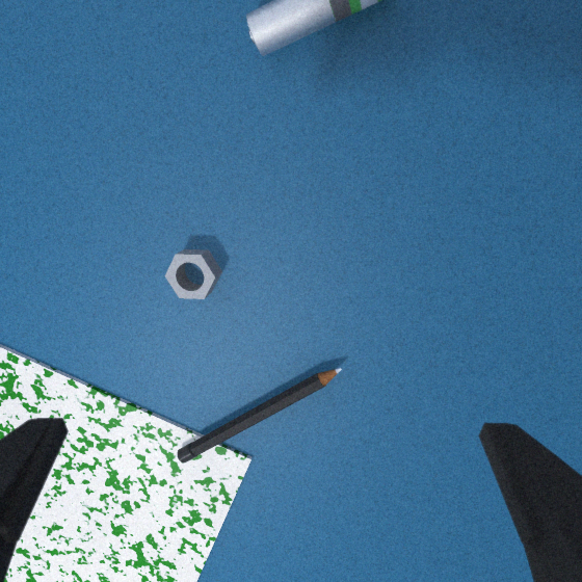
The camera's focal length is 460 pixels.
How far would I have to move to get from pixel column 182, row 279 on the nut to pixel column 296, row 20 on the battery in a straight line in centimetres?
around 10.8 centimetres
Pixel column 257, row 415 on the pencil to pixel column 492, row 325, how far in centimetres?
around 10.8 centimetres
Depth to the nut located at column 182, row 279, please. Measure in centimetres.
around 19.8 centimetres
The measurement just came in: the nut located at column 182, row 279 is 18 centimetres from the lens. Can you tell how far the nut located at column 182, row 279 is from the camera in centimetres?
18 centimetres
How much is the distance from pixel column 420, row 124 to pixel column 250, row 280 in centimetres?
around 8.3 centimetres
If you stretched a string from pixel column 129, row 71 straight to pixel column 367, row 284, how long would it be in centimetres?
around 11.7 centimetres
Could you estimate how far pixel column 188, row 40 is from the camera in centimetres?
around 15.9 centimetres
